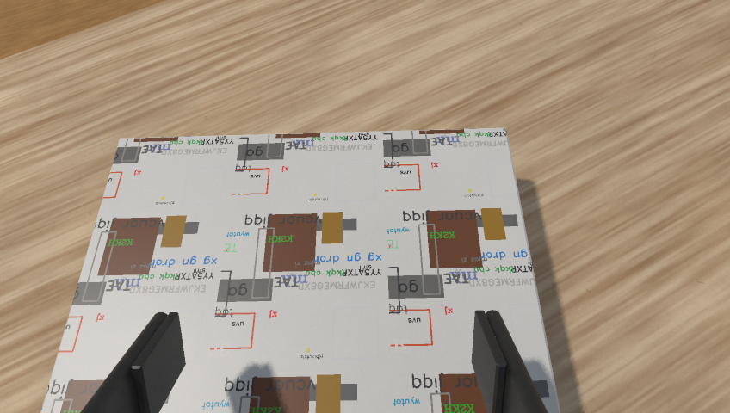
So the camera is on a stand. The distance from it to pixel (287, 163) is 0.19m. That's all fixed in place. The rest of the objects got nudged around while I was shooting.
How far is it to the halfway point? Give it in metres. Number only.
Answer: 0.095
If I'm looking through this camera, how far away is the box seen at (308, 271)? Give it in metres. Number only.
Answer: 0.168
